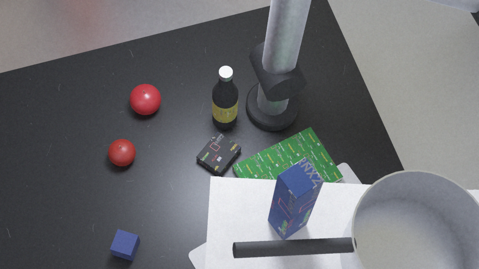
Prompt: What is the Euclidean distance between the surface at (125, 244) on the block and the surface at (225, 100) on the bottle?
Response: 38.7 cm.

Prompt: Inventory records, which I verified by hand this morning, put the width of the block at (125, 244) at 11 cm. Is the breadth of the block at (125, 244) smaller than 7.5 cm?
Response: Nope.

